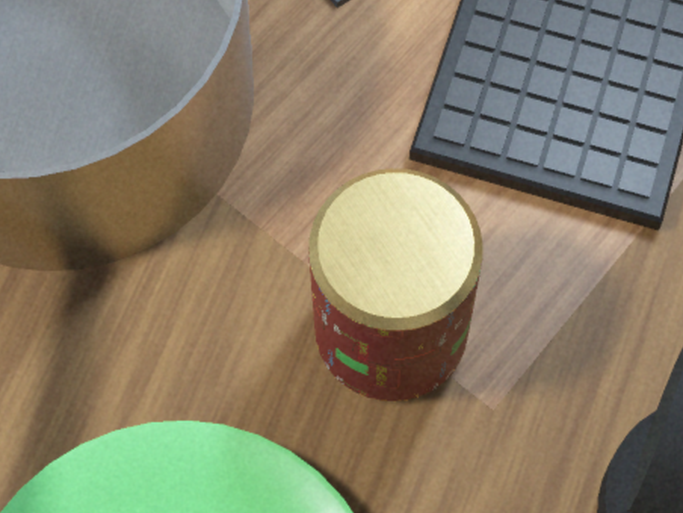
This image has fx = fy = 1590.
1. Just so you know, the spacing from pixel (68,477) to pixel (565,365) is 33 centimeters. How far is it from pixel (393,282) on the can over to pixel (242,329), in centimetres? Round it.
~18 centimeters
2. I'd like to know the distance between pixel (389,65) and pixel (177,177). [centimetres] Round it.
~20 centimeters
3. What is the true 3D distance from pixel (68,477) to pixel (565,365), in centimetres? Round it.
33 centimeters
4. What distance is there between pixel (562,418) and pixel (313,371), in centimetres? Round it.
~17 centimeters
